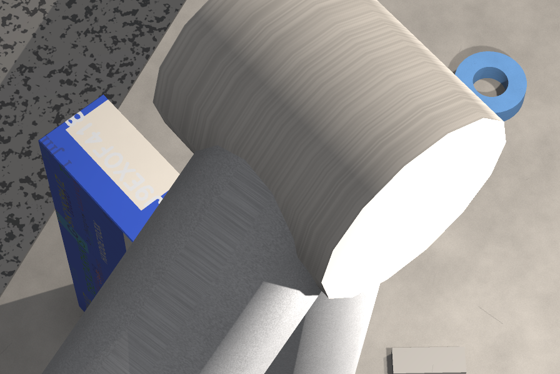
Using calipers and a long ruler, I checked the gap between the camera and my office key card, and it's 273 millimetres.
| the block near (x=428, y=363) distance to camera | 1390 millimetres |
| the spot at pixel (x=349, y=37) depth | 701 millimetres |
